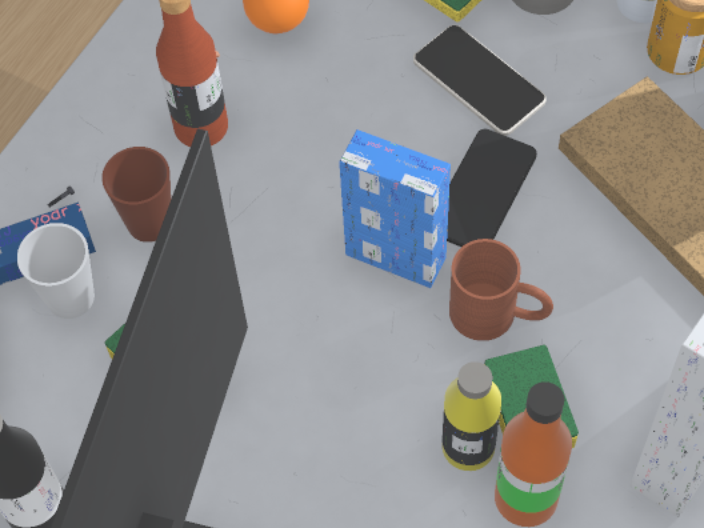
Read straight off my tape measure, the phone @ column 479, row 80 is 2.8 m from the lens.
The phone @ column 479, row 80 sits 2.8 m from the camera.
